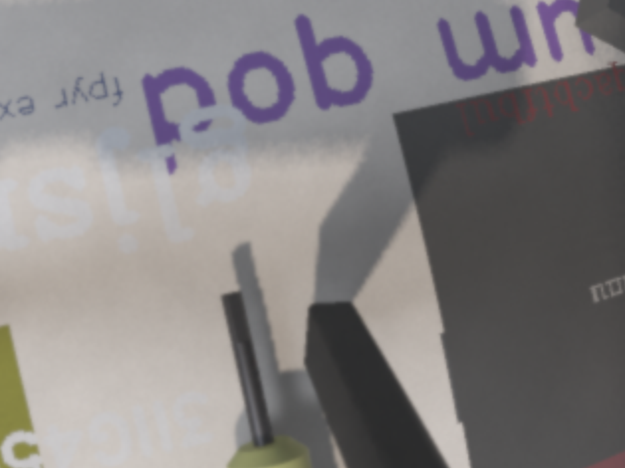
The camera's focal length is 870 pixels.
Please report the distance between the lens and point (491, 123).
20.2 cm
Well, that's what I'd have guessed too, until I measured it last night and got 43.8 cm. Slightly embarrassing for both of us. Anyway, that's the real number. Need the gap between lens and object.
43.8 cm
